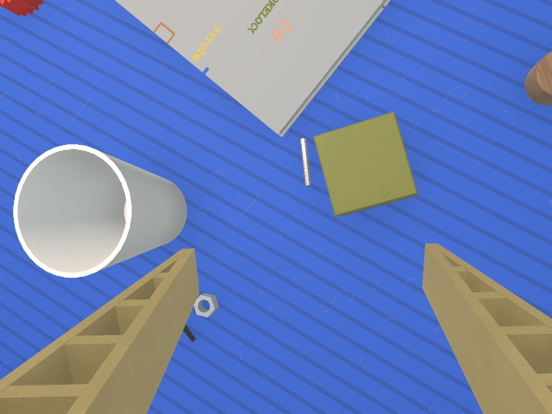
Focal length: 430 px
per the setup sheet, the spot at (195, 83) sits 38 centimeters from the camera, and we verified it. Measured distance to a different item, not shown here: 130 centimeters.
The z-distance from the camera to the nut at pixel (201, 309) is 37 centimeters.
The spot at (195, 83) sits 38 centimeters from the camera.
